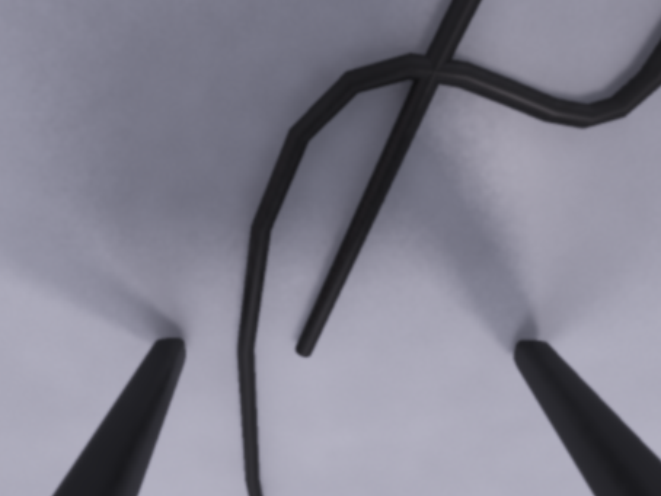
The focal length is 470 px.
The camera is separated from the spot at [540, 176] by 0.092 m.
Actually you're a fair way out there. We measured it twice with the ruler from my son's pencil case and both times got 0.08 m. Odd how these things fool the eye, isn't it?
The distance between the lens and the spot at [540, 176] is 0.08 m.
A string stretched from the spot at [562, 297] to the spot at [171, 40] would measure 0.082 m.
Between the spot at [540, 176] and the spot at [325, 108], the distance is 0.038 m.
